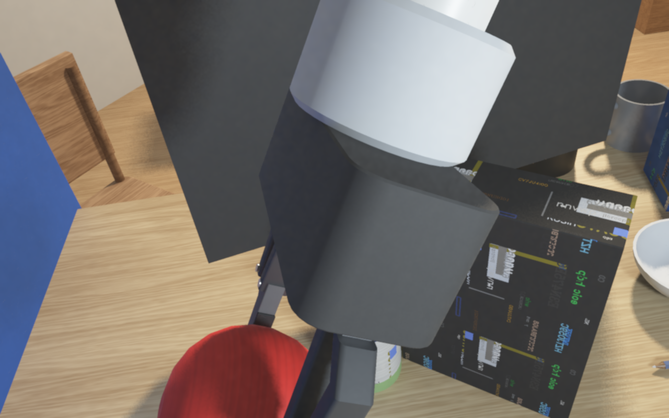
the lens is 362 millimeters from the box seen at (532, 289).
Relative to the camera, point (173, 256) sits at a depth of 626 millimeters.
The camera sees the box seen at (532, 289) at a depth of 362 millimeters.
